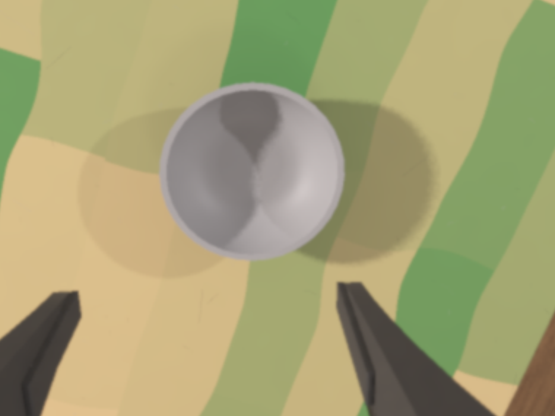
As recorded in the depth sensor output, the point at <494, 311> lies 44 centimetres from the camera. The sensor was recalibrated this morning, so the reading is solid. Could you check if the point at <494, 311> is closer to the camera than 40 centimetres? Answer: no
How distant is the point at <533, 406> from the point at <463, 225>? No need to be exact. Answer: approximately 155 centimetres
